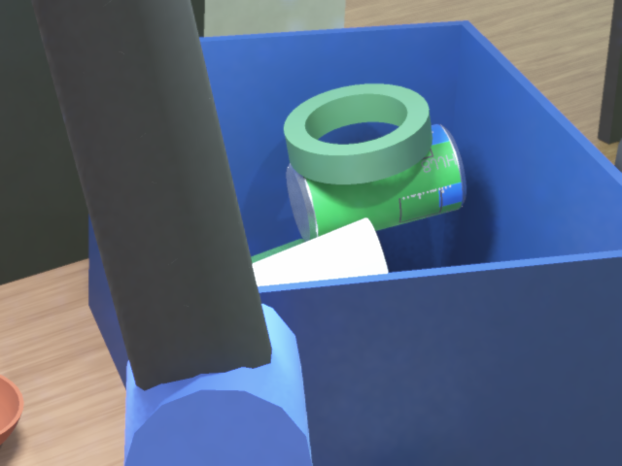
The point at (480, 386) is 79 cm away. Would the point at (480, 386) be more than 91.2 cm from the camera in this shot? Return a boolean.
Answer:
False
